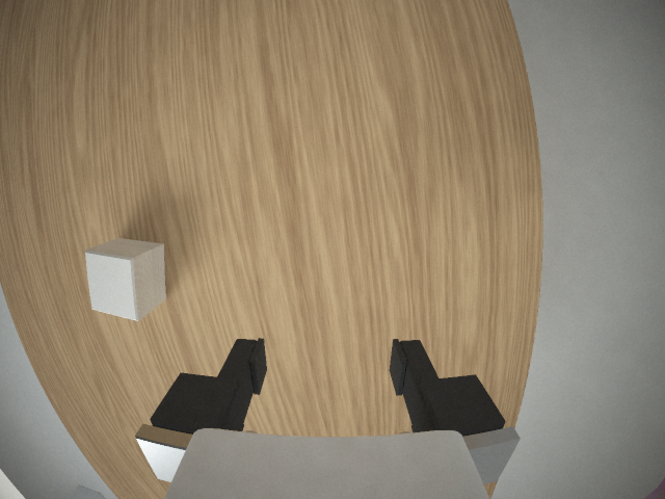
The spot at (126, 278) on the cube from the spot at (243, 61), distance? Close to 149 mm.
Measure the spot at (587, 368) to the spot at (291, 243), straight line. approx 1631 mm
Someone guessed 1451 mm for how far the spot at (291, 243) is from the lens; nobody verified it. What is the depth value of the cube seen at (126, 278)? Close to 154 mm.
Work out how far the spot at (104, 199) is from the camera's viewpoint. Depth: 183 mm.
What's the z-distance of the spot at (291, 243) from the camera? About 192 mm.
